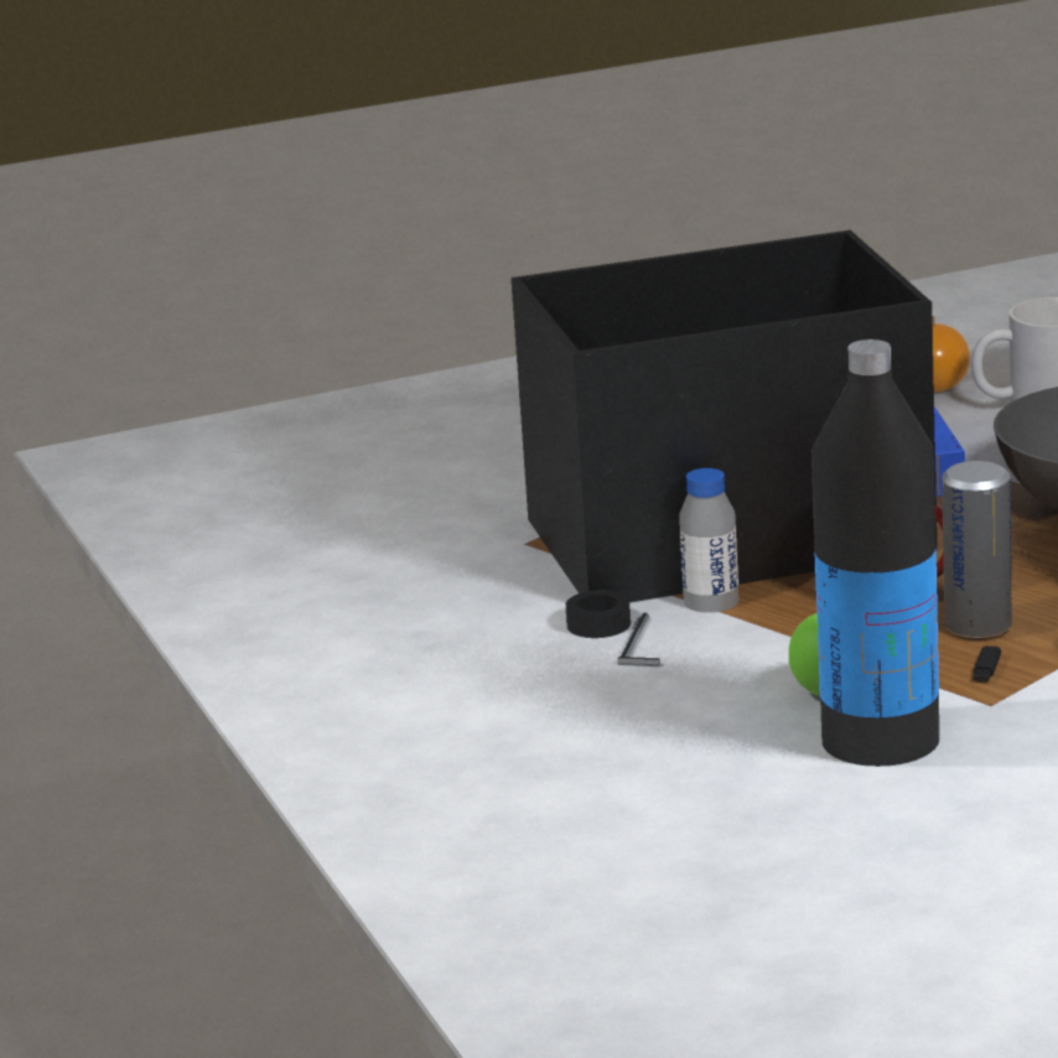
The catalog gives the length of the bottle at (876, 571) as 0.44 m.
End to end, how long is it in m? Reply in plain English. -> It's 0.44 m long.
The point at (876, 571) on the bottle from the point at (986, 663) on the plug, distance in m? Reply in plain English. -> It comes to 0.31 m.
